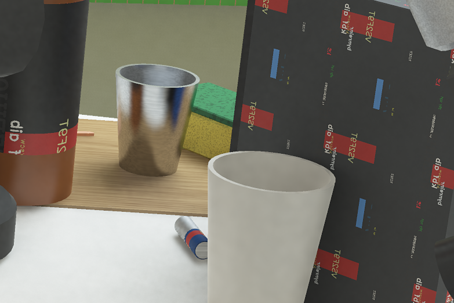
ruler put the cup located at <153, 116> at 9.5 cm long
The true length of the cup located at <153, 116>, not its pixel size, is 9.5 cm.
